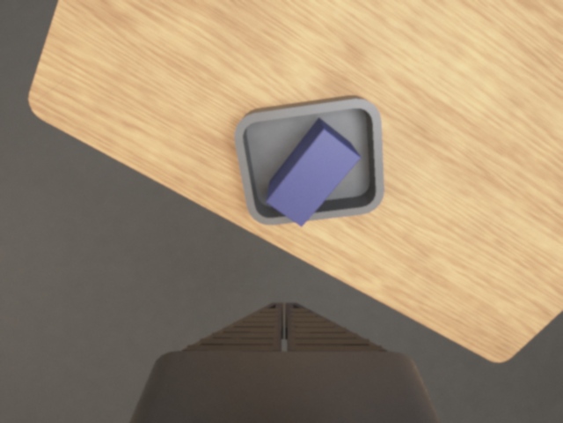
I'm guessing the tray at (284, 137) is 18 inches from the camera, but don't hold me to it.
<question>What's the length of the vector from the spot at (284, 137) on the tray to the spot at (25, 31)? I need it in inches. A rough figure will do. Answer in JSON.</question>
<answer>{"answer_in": 10}</answer>
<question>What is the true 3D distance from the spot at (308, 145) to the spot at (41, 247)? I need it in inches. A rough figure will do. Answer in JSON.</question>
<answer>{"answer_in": 13}</answer>
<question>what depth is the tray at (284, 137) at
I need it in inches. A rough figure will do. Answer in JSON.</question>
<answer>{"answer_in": 14}</answer>
